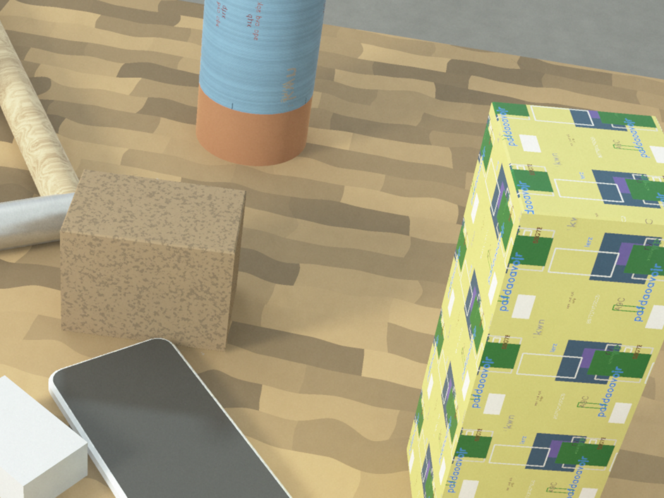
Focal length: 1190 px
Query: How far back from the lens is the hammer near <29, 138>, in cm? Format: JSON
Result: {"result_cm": 73}
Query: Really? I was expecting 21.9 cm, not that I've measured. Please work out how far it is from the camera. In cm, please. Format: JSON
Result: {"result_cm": 73}
